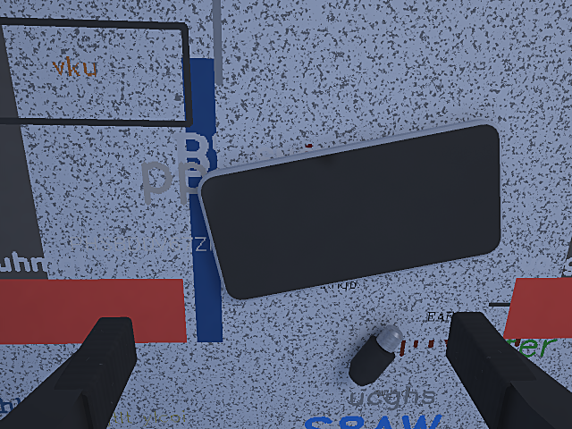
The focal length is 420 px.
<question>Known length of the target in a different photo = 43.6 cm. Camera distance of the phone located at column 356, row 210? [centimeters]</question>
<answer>around 22.4 cm</answer>
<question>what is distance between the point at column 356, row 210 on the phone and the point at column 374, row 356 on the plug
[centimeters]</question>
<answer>around 8.9 cm</answer>
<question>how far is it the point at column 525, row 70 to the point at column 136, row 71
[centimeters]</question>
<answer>around 19.6 cm</answer>
